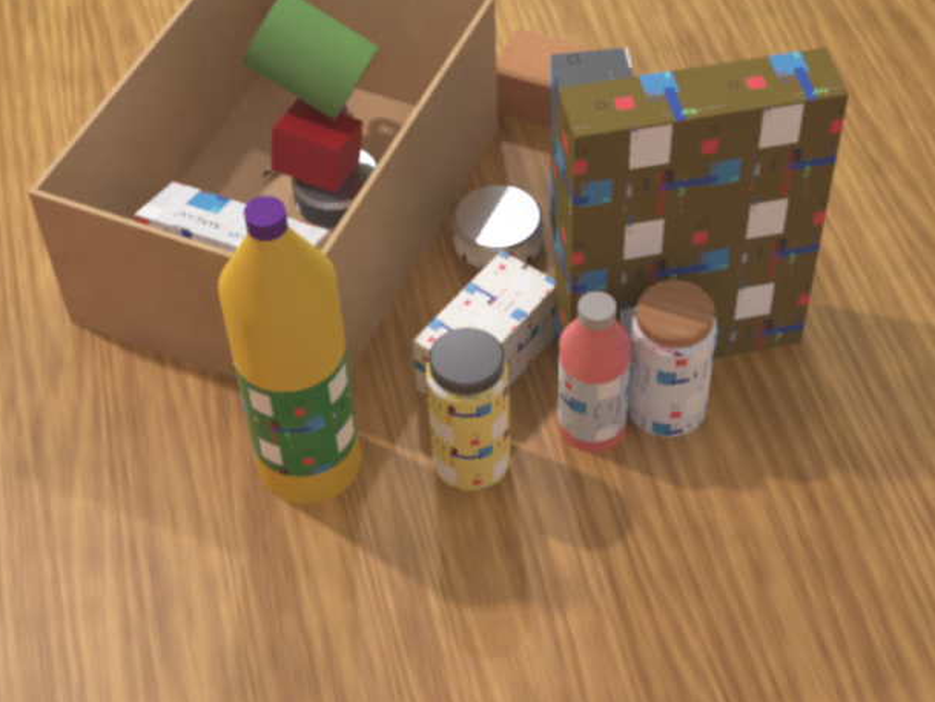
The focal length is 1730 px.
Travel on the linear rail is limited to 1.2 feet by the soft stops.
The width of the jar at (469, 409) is 0.2 feet.
